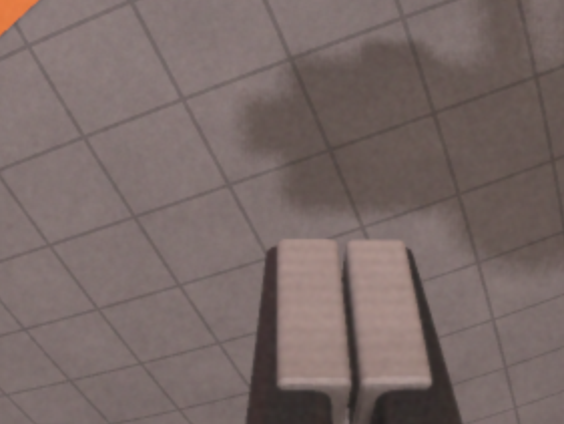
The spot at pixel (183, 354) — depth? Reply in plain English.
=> 26.9 centimetres.
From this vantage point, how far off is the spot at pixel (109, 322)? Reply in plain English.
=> 25.7 centimetres or so.
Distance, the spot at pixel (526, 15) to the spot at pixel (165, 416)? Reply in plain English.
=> Somewhere around 21 centimetres.
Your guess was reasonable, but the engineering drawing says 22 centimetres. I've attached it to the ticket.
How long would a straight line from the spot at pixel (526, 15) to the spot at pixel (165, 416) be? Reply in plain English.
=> According to the information above, 22 centimetres.
